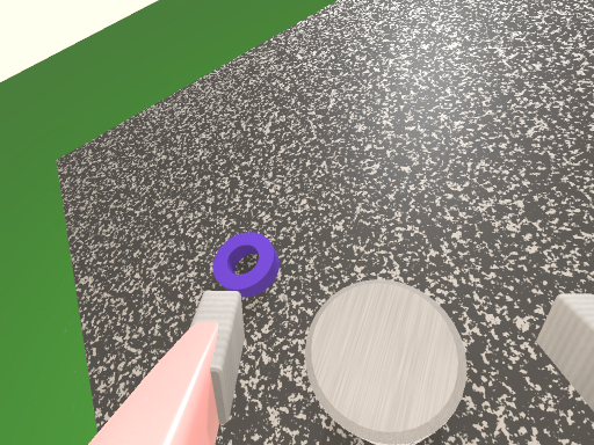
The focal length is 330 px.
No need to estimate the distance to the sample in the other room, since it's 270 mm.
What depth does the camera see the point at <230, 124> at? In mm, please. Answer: 477 mm
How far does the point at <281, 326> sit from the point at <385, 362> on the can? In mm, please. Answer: 150 mm
